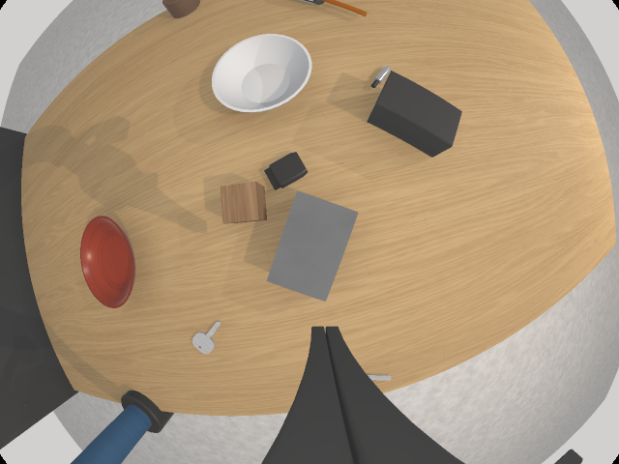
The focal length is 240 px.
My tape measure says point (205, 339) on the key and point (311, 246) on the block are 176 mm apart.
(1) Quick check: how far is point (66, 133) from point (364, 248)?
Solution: 548 mm
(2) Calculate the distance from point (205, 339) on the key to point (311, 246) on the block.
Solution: 176 mm
